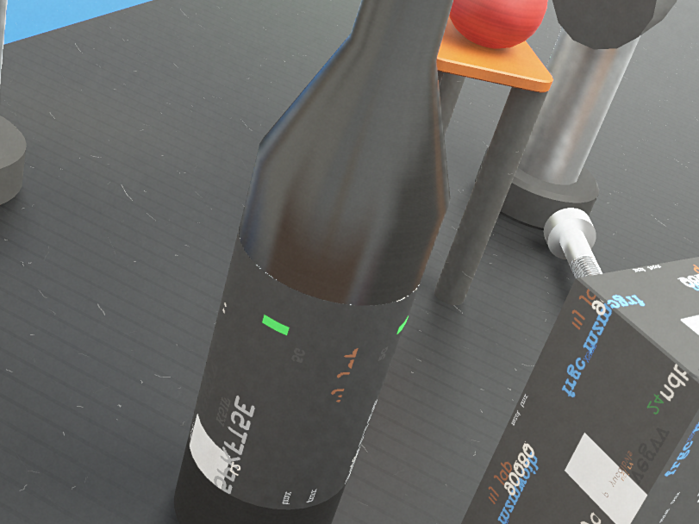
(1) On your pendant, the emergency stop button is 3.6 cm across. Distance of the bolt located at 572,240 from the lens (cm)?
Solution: 74.6 cm.
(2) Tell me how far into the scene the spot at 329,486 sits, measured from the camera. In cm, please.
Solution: 42.7 cm.
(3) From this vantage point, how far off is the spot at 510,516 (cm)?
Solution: 37.9 cm.
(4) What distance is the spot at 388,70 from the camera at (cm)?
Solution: 33.9 cm.
